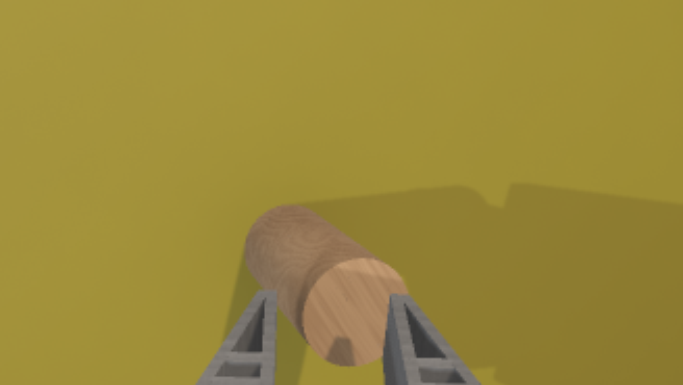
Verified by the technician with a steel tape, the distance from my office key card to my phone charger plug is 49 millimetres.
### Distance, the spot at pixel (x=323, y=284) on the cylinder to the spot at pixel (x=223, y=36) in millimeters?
76 millimetres

